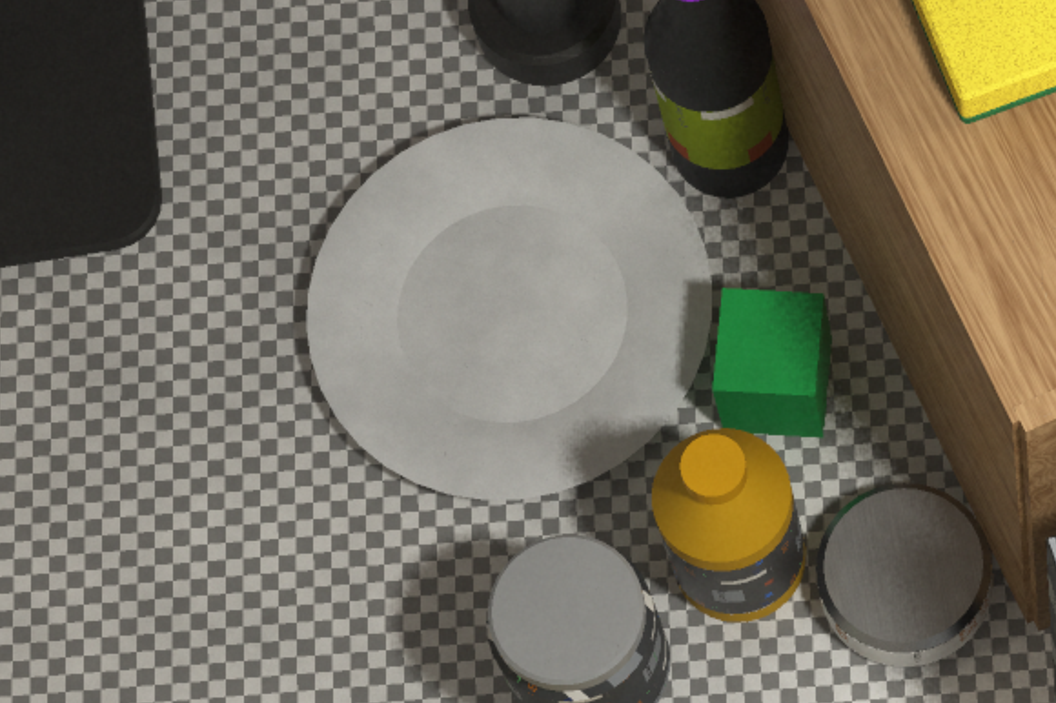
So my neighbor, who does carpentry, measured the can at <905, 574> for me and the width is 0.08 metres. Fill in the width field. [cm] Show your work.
Real size = 8.0 cm (from the question)
Answer: 8.0 cm
